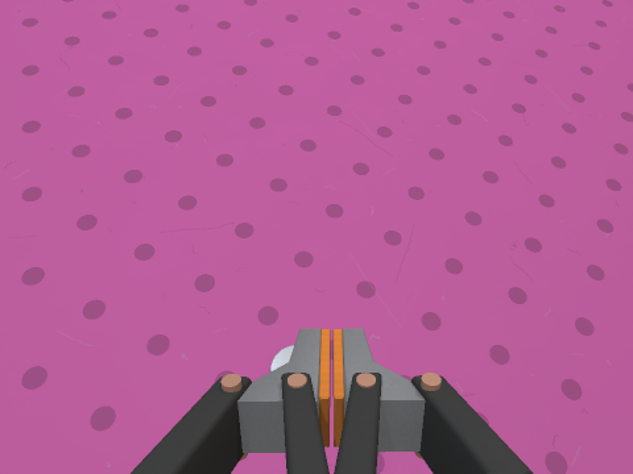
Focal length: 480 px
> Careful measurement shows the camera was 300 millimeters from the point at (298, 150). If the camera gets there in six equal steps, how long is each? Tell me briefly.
Going by the figure you gave, it's 50 millimeters.
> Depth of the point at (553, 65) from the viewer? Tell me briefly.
It's 366 millimeters away.
